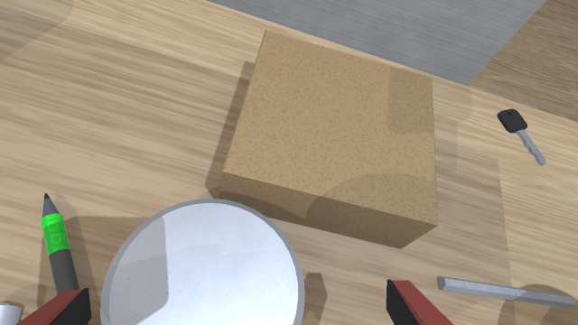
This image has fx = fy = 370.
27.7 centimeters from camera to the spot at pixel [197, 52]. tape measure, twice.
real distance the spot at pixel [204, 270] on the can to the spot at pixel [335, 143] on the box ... 9.4 centimeters.
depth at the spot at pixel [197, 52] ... 27.7 centimeters.
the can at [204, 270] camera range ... 16.7 centimeters.
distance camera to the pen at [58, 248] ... 18.4 centimeters.
